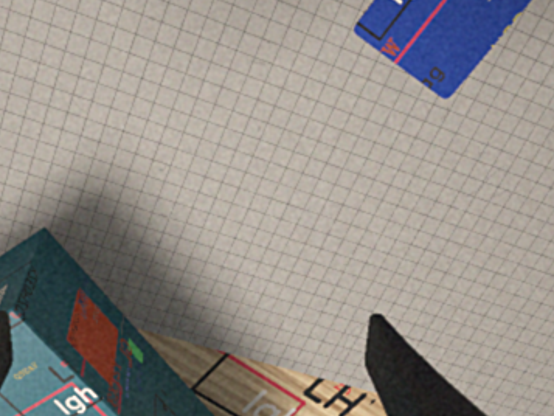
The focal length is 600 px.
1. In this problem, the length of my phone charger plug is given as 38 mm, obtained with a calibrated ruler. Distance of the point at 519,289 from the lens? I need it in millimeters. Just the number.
318
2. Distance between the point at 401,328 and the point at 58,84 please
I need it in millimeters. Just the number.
205
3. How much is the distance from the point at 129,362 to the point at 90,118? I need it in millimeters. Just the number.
109
